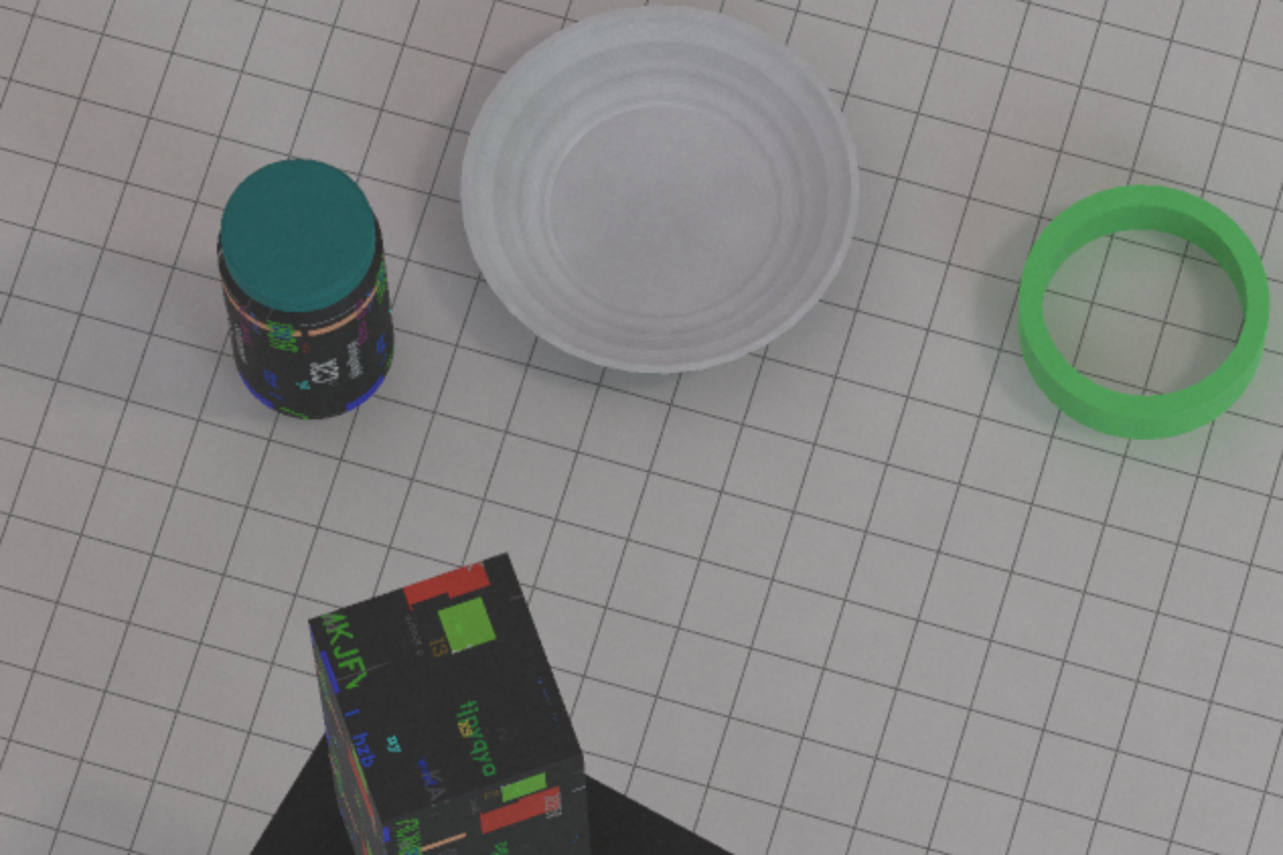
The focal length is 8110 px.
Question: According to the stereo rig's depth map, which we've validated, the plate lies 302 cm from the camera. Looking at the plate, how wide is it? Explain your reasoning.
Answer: Depth ≈ 302.0 cm (as stated)
Endpoints: (461, 189), (858, 189)
Span in the image = 858 - 461 = 397 px
Actual span = depth * span in the image / focal length = 302.0 * 397 / 8110 = 14.8 cm
